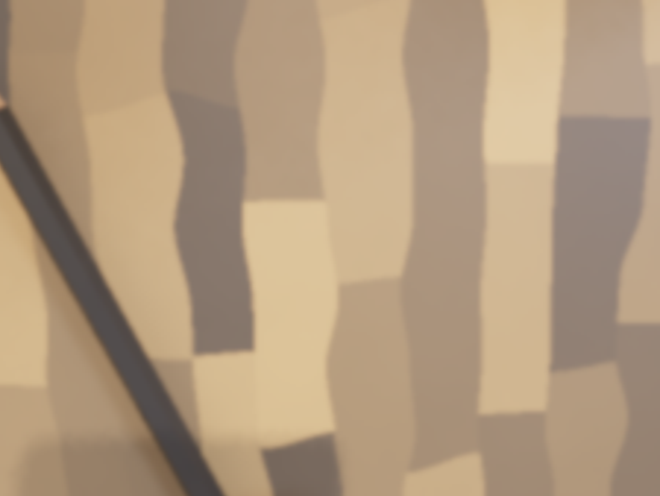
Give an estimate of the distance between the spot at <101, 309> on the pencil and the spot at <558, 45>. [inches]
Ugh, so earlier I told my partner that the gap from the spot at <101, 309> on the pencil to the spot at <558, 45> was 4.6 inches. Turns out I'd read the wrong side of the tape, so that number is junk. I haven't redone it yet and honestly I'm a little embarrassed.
4.4 inches
